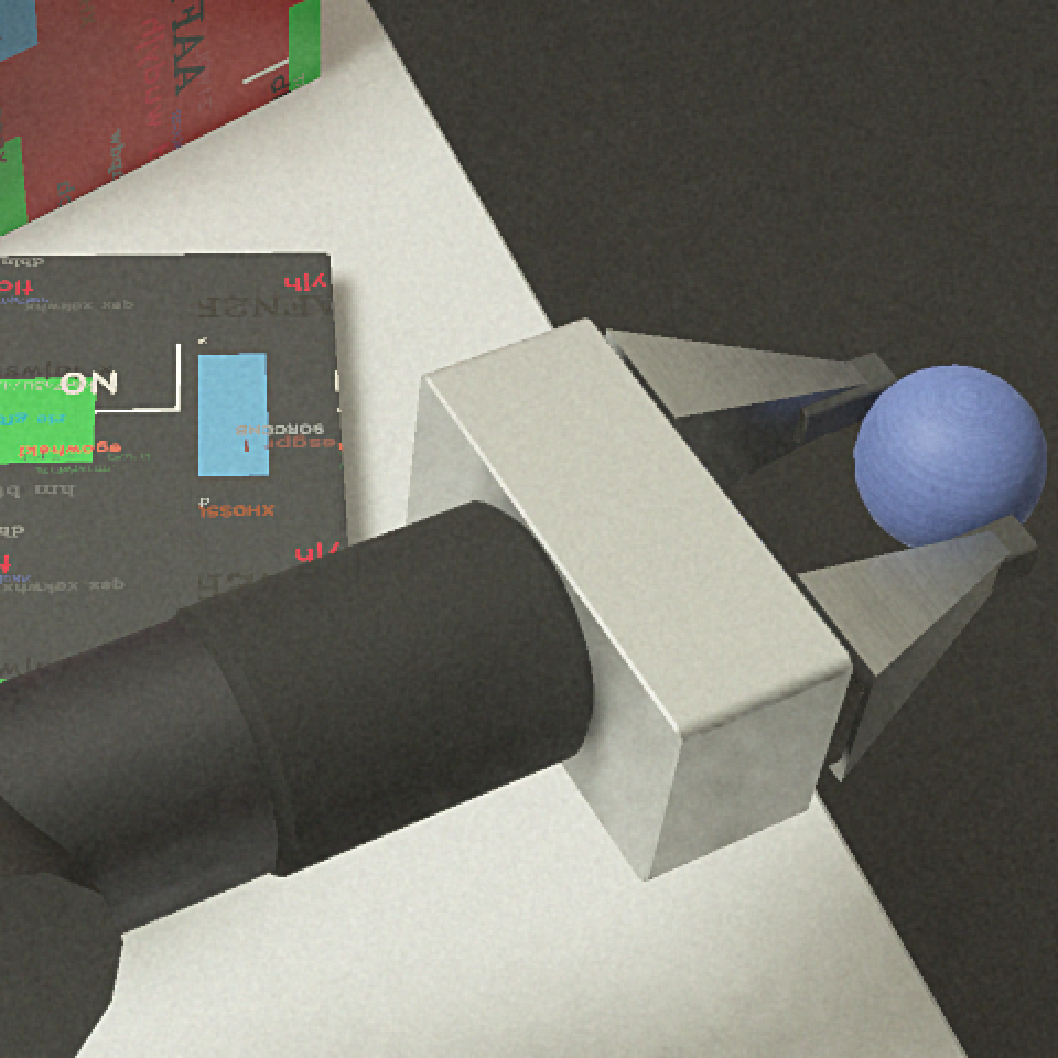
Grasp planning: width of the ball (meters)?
About 0.038 metres across.
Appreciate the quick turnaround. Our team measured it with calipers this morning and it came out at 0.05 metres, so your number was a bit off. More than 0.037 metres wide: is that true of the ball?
yes
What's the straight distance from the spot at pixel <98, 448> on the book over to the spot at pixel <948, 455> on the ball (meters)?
I get 0.431 metres.
